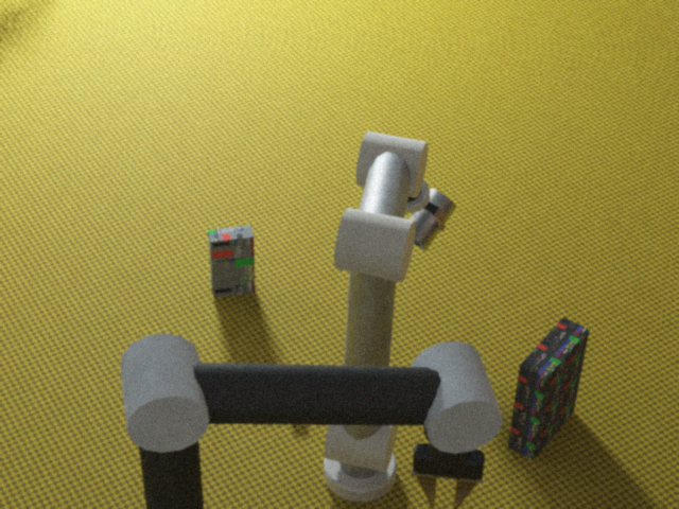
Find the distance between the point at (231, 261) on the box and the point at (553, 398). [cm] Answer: 75
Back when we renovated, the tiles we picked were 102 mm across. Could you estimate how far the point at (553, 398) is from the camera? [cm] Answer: 262
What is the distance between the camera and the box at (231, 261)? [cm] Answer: 295
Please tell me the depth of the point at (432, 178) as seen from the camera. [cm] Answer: 333
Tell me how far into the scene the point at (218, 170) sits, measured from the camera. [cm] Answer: 334
